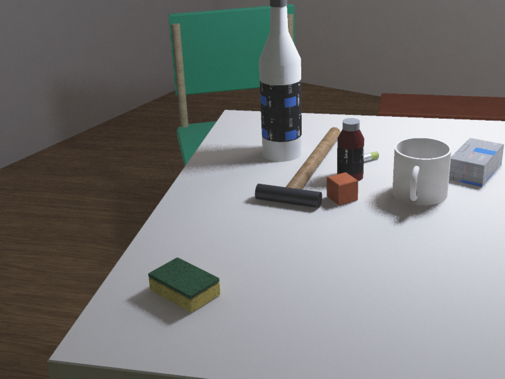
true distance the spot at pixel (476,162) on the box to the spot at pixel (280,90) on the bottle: 36.2cm
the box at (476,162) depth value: 127.7cm
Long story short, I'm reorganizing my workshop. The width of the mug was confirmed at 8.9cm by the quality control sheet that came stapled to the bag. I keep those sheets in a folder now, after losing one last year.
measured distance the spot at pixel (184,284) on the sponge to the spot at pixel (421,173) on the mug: 44.4cm
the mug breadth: 8.9cm
